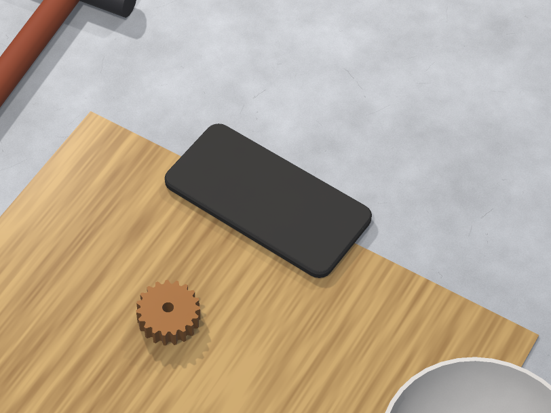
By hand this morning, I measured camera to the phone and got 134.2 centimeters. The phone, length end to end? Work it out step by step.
Depth ≈ 134.2 cm (your figure)
Endpoints: (188, 149), (350, 248)
Size in the image = √((350 - 188)² + (248 - 149)²) = 190 px
Focal length ≈ 1260 px
Physical size = depth × size in the image / focal length = 134.2 × 190 / 1260 = 20.2 cm
